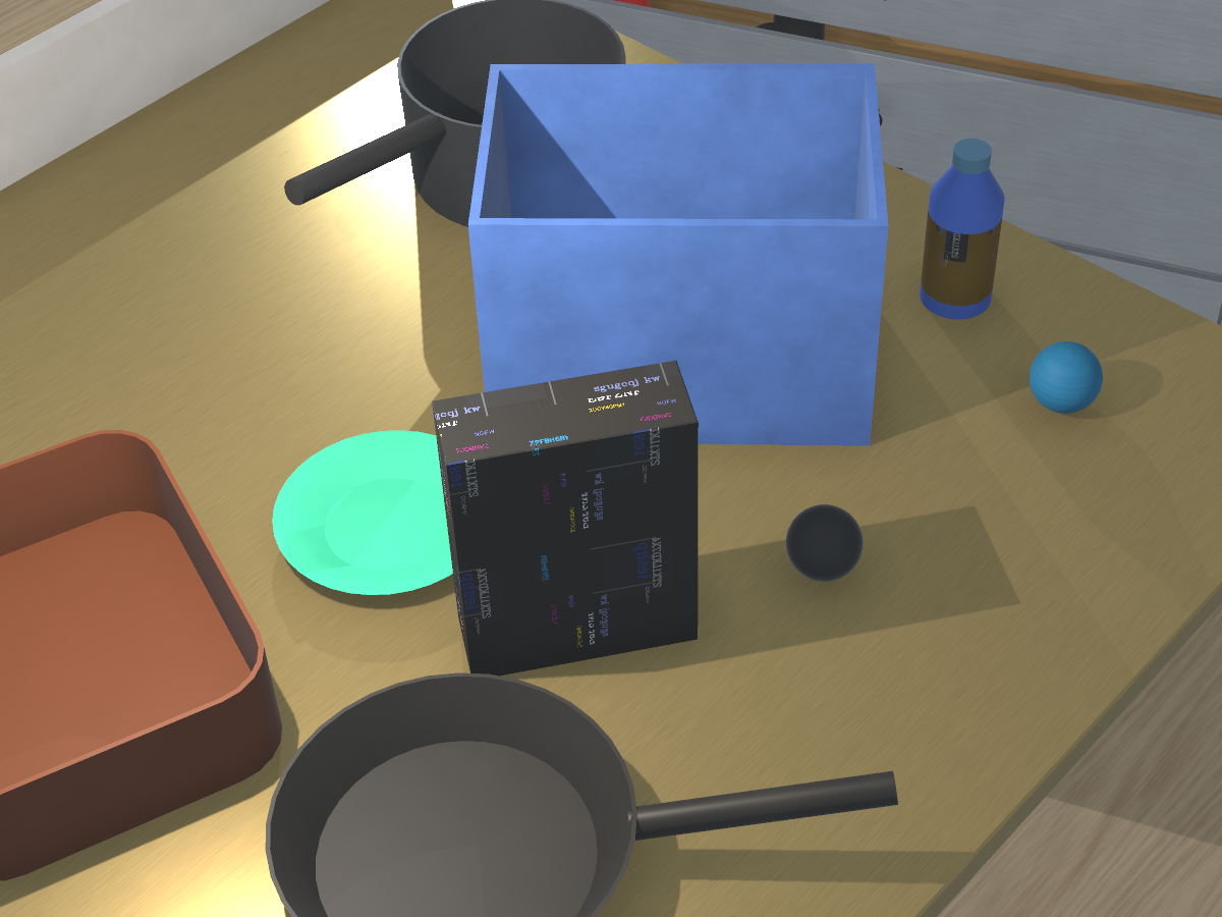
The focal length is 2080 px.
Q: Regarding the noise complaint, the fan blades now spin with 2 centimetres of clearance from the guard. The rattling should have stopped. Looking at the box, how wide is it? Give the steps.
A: Distance ≈ 138.6 cm
Edges: (449, 541), (698, 499)
Size in the image = √((698 - 449)² + (541 - 499)²) = 253 px
Physical size = distance · size in the image / focal length = 138.6 · 253 / 2080 = 16.9 cm
